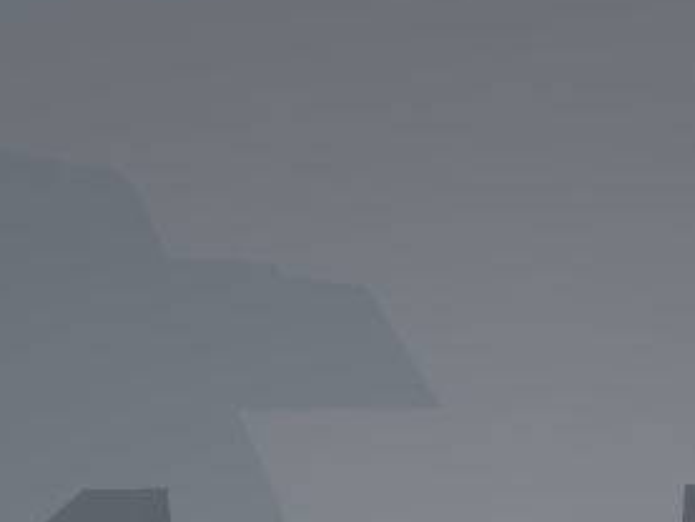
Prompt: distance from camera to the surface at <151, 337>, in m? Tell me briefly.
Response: The camera is 0.246 m from the surface at <151, 337>.

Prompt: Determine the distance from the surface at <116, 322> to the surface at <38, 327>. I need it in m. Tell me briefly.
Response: Just about 0.025 m.

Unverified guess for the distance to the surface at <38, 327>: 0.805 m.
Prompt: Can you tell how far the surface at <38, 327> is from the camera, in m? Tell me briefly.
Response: Somewhere near 0.256 m.

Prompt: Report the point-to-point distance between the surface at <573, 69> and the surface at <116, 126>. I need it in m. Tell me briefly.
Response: Around 0.244 m, point to point.

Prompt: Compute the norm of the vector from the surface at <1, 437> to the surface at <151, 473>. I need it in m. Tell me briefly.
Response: They're about 0.048 m apart.

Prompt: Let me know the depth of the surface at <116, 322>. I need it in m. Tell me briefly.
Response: Roughly 0.254 m.

